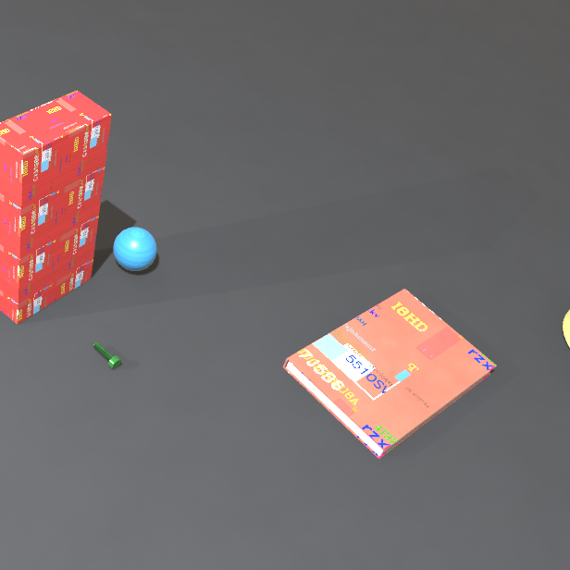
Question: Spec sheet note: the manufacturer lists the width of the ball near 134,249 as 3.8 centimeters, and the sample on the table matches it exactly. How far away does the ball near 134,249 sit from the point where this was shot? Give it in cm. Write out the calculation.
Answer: Physical span: about 3.8 cm (your figure)
Edge pixels: (119, 233), (150, 264)
Apparent span = sqrt((150 - 119)^2 + (264 - 233)^2) = 44 px
Focal length: about 820 px
Depth = focal length * physical span / apparent span = 820 * 3.8 / 44 = 70.8 cm
